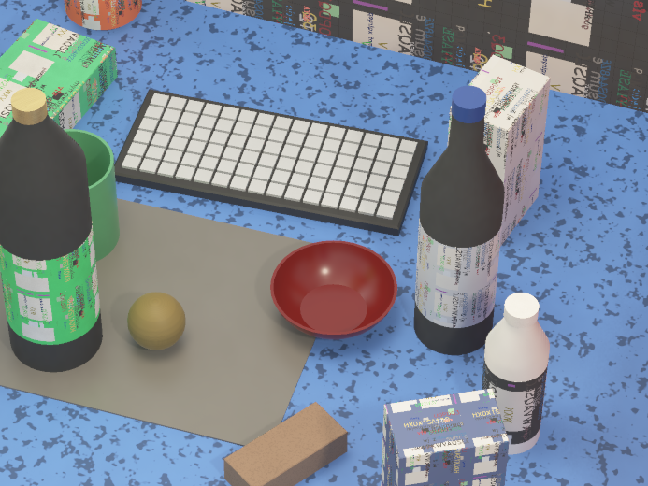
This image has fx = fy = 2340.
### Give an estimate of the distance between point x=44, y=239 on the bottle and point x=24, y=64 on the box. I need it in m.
0.41 metres

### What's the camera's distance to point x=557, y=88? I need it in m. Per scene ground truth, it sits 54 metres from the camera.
I think there's been a mix-up: it looks like 2.63 metres, not 54 metres.

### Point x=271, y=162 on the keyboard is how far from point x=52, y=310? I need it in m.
0.34 metres

